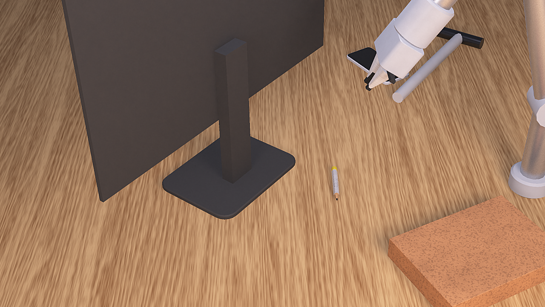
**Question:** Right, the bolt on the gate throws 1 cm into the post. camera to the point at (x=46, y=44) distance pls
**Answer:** 190 cm

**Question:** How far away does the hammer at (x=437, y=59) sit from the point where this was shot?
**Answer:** 177 cm

